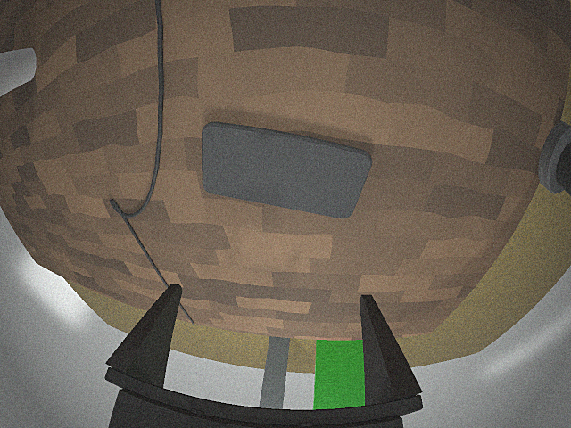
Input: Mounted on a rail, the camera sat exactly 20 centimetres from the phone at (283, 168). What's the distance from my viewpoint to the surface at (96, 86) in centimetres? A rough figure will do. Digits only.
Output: 16
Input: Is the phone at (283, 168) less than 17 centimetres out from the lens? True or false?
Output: False
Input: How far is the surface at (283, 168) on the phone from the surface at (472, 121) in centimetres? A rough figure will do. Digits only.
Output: 19
